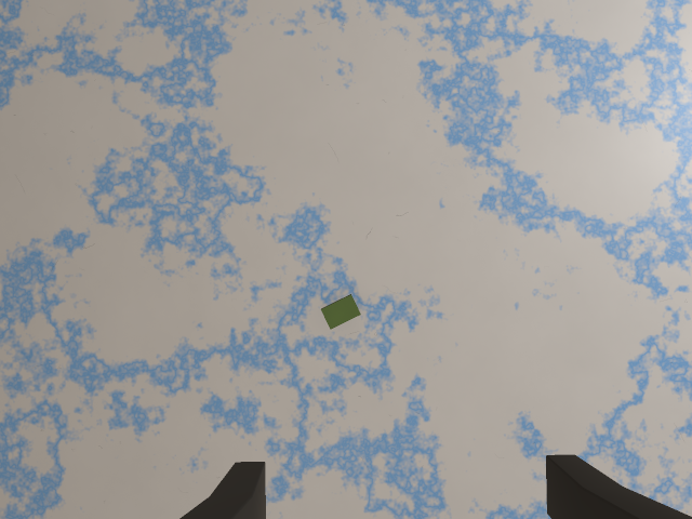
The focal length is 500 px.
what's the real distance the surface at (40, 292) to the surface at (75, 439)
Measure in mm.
134 mm
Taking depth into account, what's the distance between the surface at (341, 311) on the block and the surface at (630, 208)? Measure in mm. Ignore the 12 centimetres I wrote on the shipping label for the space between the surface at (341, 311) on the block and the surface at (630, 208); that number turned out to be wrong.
280 mm
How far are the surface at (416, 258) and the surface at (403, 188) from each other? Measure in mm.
65 mm
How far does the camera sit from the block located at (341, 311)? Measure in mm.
436 mm
